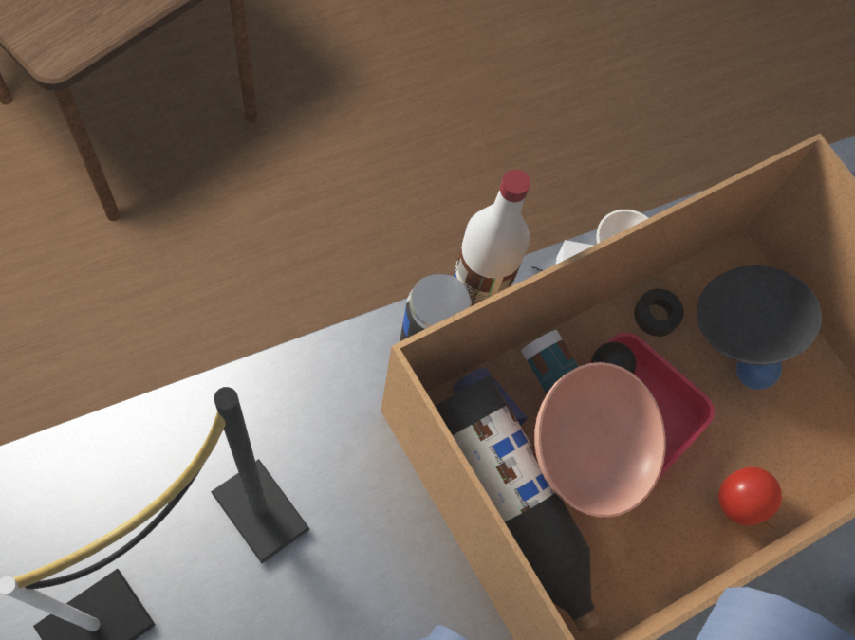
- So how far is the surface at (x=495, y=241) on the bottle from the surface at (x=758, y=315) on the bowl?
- 41.4cm
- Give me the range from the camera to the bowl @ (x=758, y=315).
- 125.5cm
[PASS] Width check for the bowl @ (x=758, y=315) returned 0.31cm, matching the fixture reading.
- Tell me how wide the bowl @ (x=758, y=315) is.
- That 0.31cm doesn't fit this picture. I'd estimate 15.2cm.
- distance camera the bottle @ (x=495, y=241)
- 107.8cm
